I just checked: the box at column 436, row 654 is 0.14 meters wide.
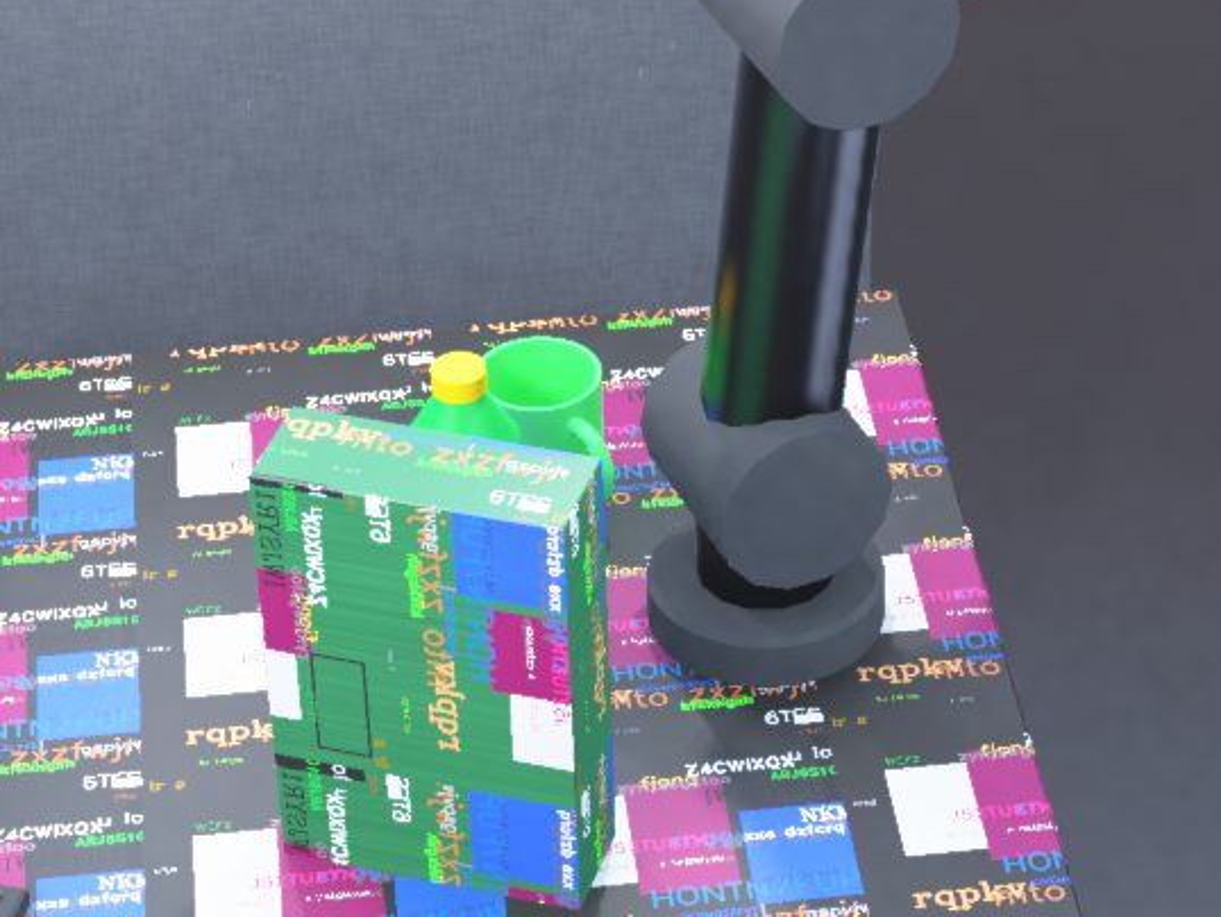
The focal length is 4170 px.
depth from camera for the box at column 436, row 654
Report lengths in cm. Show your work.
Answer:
Physical span ~ 14.0 cm (your figure)
Edges: (266, 664), (606, 652)
Apparent span = sqrt((606 - 266)**2 + (664 - 652)**2) = 340 px
Distance = focal length * physical span / apparent span = 4170 * 14.0 / 340 = 171.7 cm
